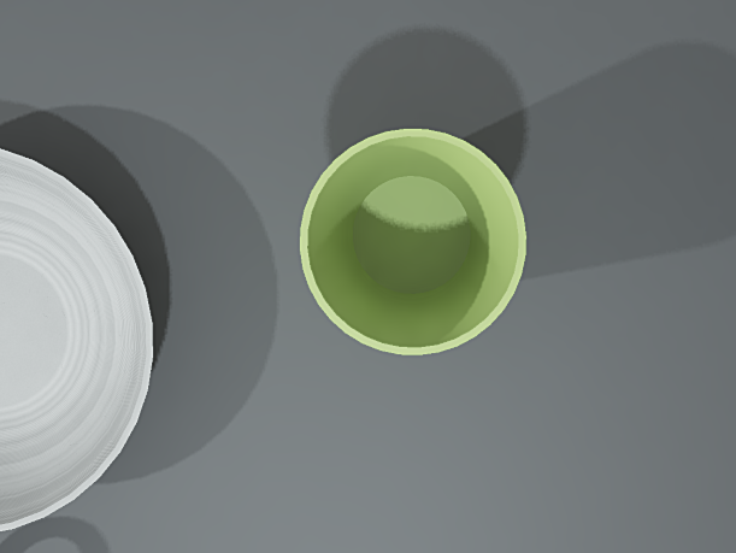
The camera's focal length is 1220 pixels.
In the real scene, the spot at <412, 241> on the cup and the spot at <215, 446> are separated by 141 mm, point to point.
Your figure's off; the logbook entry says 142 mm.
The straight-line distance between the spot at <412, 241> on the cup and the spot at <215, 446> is 142 mm.
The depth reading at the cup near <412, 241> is 599 mm.
